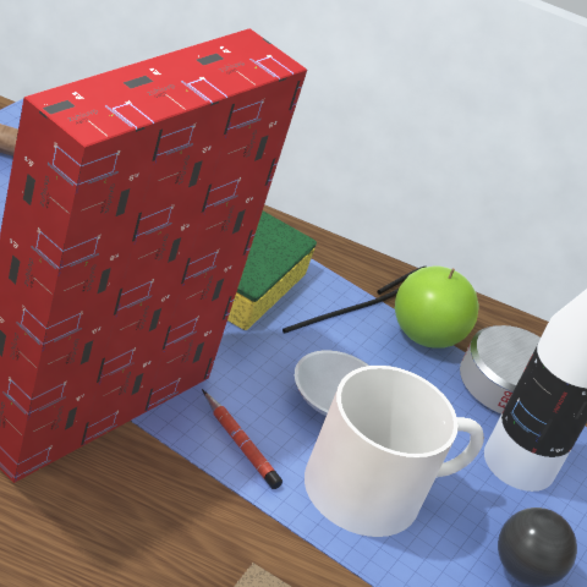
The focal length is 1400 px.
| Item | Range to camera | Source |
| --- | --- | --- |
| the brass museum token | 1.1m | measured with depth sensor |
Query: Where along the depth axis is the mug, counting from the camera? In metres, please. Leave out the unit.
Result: 0.981
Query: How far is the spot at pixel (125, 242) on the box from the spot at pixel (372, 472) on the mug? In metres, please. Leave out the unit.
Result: 0.246
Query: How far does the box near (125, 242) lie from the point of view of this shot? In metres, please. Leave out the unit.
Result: 0.89
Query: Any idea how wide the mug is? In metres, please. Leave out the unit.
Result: 0.123
